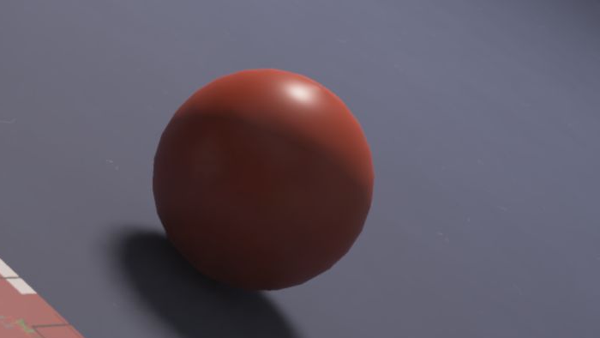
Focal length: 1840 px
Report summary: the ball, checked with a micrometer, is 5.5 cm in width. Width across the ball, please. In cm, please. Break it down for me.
True size = 5.5 cm (as stated)
Answer: 5.5 cm
